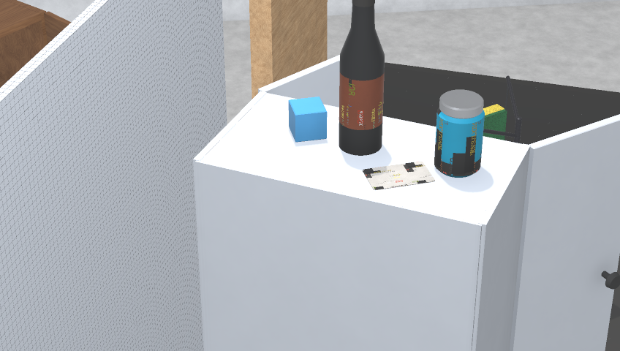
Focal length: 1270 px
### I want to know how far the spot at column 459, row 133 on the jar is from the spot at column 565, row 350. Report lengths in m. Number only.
0.5

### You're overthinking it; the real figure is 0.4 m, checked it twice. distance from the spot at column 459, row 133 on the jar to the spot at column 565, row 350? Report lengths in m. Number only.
0.4

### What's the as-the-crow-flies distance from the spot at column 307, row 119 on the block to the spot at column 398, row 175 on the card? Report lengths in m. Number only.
0.1

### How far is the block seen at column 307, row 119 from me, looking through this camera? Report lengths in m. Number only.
1.3

